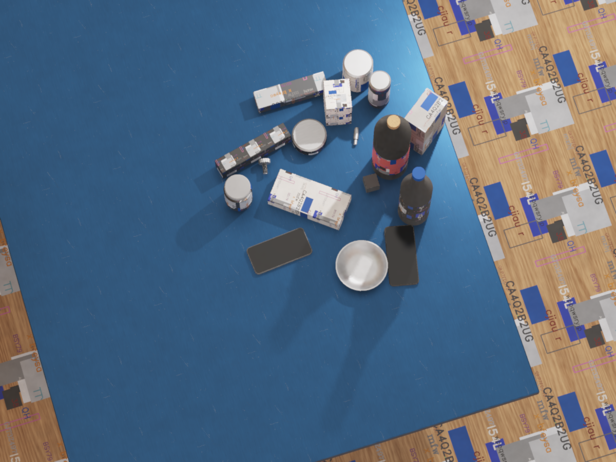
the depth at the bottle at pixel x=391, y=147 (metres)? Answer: Around 4.9 metres
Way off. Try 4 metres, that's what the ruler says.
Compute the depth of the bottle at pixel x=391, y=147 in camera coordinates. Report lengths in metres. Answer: 4 metres
